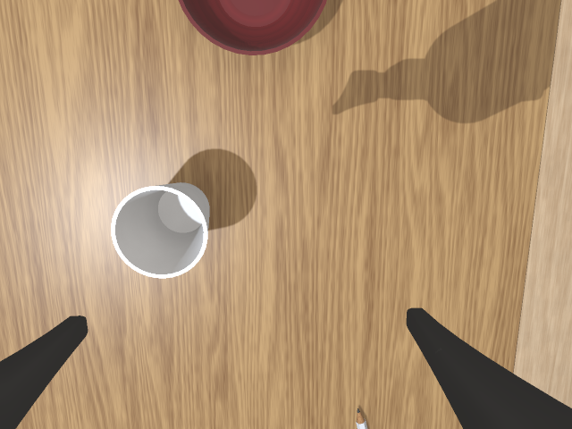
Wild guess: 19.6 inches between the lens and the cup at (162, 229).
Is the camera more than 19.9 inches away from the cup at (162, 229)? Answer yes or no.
no
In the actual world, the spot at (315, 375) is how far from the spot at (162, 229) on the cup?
around 8.3 inches
